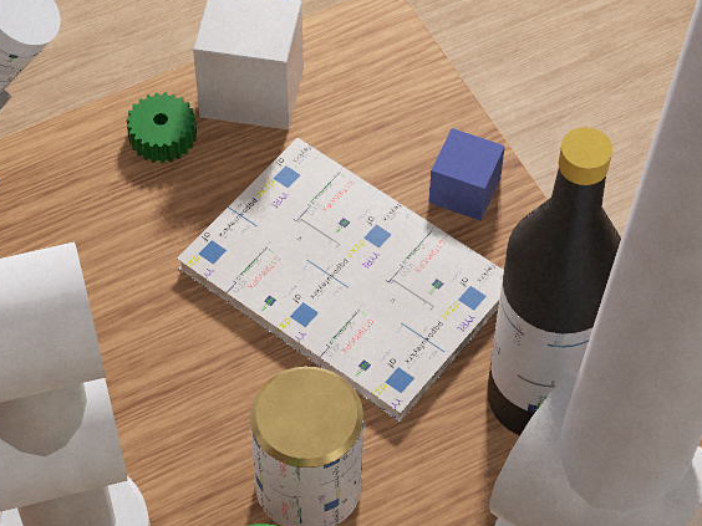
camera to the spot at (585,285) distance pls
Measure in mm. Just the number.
1157
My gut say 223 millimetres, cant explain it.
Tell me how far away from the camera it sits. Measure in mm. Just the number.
1157
